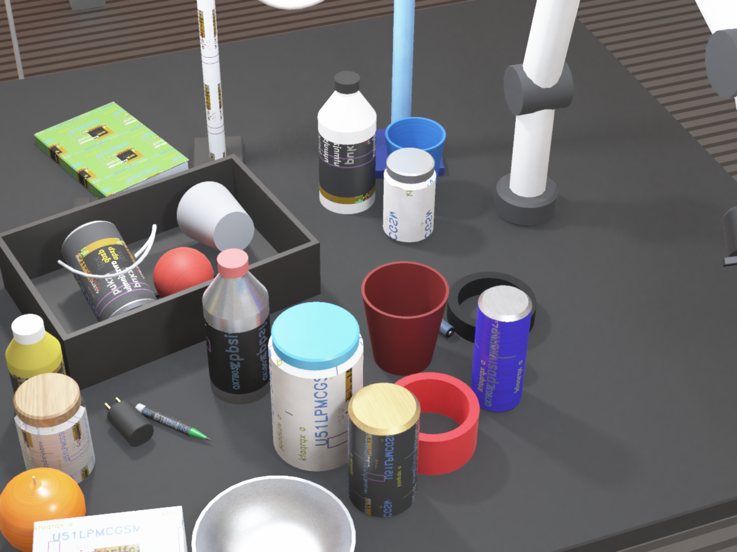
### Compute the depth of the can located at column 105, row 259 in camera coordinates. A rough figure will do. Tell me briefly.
142 cm, roughly.

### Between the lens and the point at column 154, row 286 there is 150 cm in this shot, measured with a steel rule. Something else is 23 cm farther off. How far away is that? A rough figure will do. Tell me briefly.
That would be 173 cm.

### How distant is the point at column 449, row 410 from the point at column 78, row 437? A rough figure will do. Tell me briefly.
37 cm

